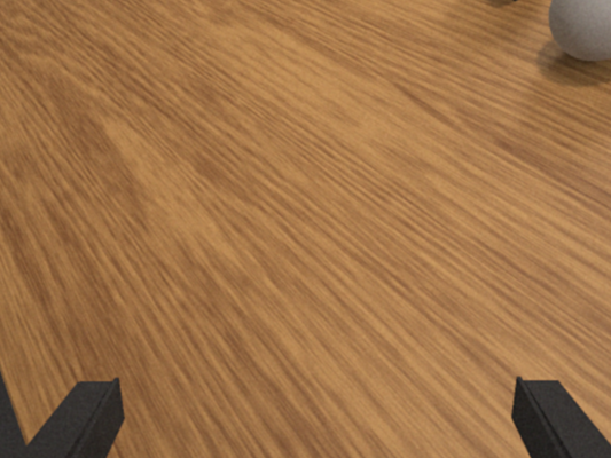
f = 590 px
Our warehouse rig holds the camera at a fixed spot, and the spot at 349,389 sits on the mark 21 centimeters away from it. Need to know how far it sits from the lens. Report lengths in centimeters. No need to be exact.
The answer is 21 centimeters.
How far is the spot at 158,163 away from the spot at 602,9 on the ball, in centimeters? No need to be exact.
It comes to 22 centimeters.
